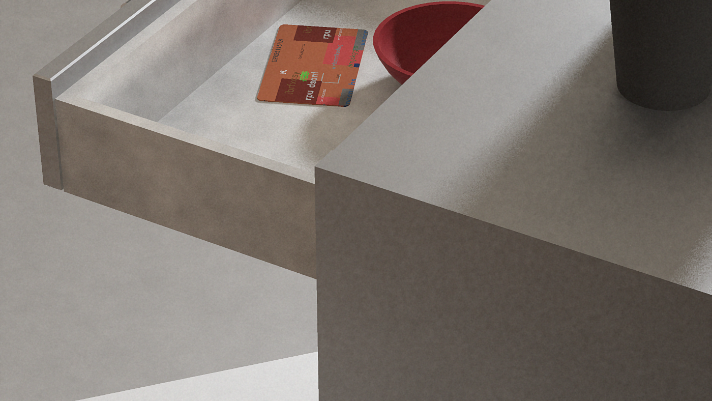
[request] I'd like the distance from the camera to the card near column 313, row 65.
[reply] 132.8 centimetres
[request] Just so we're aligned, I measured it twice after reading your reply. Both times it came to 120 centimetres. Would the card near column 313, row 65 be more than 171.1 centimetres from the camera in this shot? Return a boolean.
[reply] false
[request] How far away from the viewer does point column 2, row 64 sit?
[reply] 307.7 centimetres
